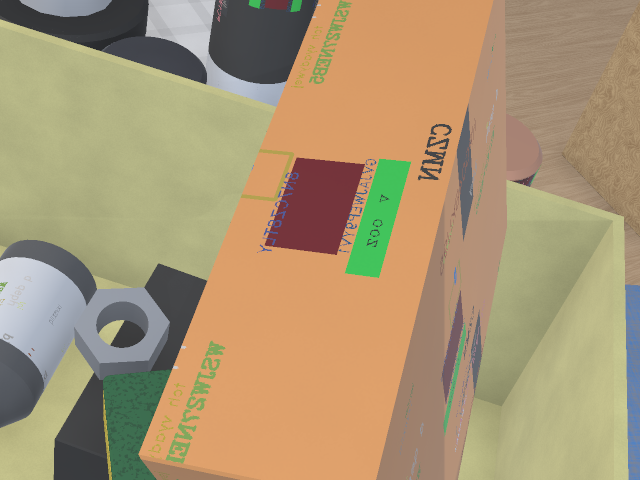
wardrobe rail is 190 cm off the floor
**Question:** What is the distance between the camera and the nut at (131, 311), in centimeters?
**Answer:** 45.7 centimetres

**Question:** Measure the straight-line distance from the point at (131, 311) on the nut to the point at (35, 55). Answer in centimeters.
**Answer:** 14.8 centimetres

